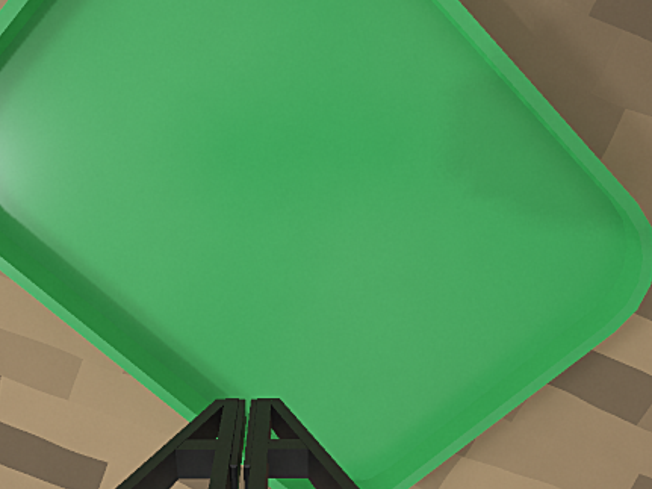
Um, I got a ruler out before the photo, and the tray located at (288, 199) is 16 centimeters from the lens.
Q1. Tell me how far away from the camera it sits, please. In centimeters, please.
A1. 16 centimeters

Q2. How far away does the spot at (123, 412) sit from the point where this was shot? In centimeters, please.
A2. around 18.4 centimeters

